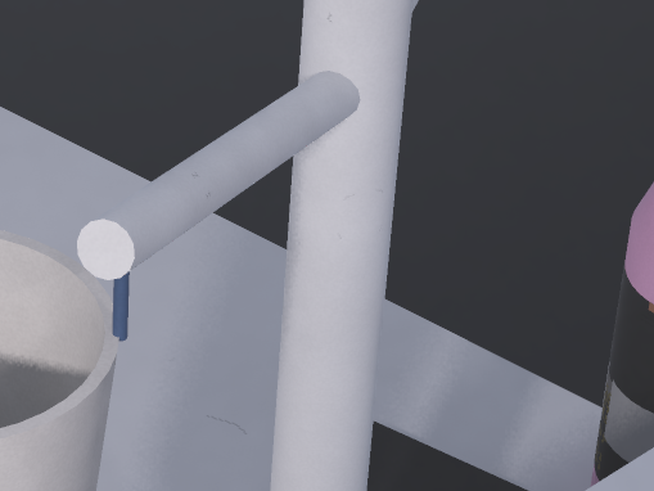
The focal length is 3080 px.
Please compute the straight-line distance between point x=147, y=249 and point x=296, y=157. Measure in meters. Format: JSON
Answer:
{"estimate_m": 0.139}
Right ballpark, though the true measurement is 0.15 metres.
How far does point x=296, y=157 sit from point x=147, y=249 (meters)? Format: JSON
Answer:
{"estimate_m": 0.15}
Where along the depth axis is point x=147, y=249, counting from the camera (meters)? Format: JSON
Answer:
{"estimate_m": 0.659}
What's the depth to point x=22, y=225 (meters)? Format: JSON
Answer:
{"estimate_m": 1.207}
